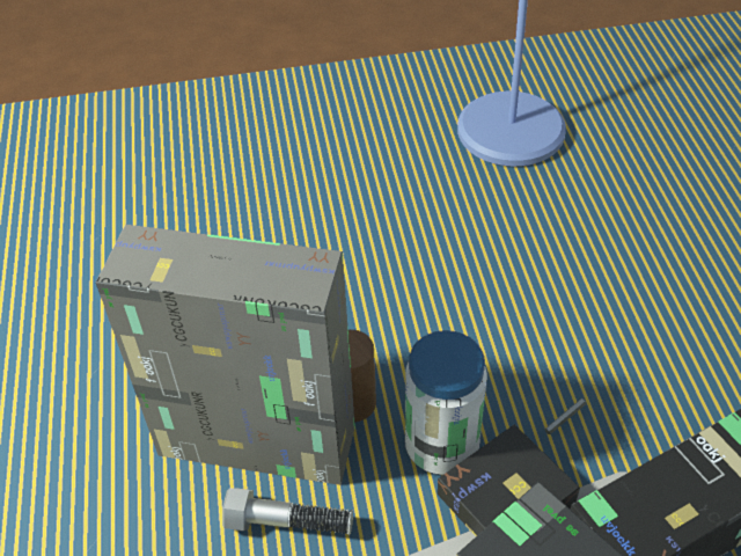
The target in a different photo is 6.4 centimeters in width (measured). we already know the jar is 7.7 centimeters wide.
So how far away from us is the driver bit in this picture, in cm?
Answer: 106.1 centimeters from the camera.
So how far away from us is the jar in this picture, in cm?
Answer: That's 92.4 centimeters.
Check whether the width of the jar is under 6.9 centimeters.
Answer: no
